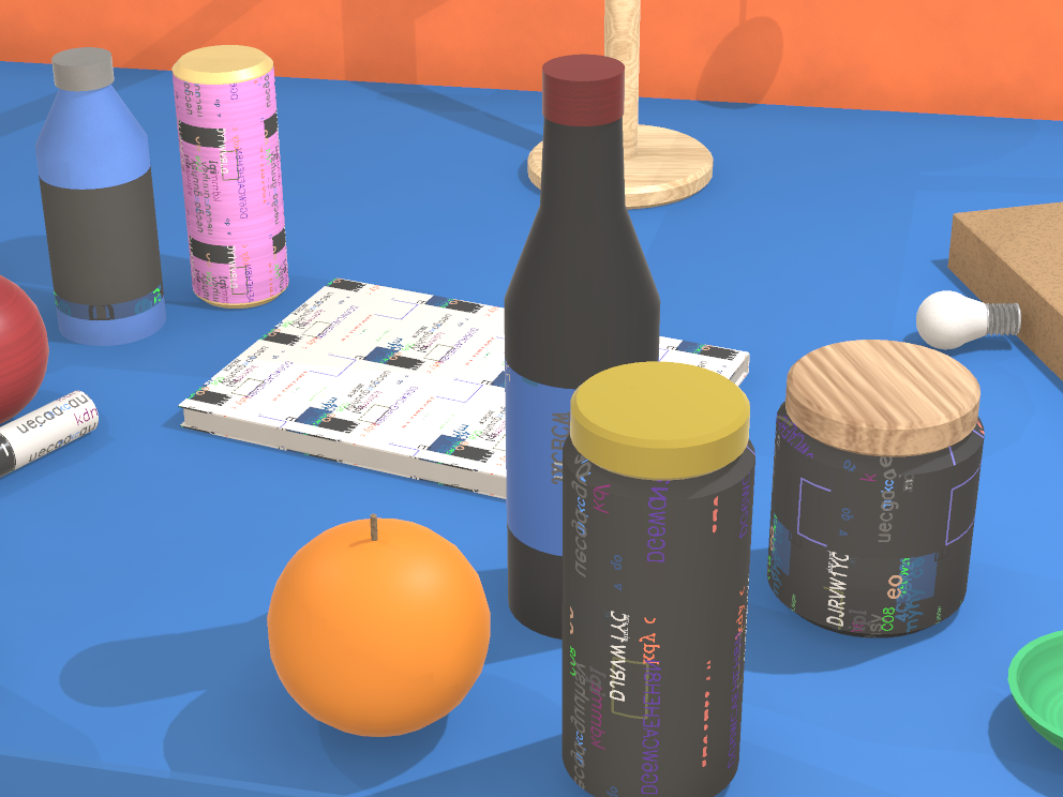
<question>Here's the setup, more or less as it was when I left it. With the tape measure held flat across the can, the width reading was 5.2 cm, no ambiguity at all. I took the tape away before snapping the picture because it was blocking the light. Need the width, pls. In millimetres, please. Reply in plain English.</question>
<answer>52 mm</answer>
